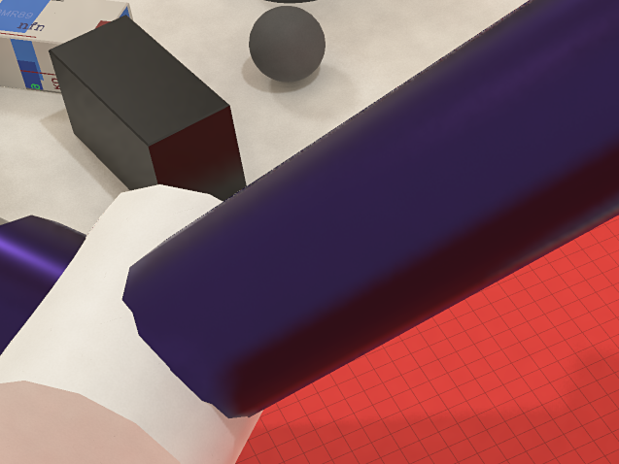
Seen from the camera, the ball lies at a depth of 792 millimetres.
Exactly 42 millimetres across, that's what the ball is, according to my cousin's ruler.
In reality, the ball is 42 millimetres wide.
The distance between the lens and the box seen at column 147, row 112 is 720 millimetres.
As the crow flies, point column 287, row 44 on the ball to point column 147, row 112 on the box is 107 millimetres.
